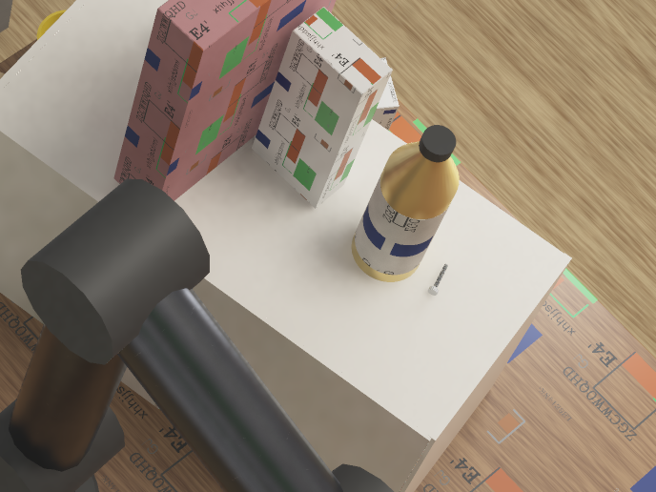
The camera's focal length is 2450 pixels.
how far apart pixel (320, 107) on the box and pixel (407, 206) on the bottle 0.12 m
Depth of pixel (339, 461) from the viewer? 2.33 m
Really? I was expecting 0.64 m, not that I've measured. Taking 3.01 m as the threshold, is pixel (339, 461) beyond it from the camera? nope
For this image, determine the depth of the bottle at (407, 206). 2.15 m
